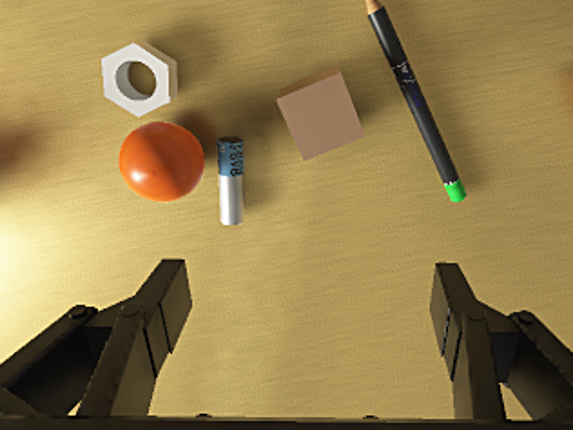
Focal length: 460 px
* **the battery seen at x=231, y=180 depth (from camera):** 27 cm.
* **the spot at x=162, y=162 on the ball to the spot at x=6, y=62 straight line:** 10 cm.
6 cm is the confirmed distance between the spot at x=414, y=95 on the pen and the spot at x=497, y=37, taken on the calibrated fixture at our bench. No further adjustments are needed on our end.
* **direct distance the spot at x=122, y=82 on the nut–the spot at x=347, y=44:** 13 cm.
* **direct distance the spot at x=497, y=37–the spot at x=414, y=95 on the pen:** 6 cm.
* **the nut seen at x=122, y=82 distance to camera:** 27 cm.
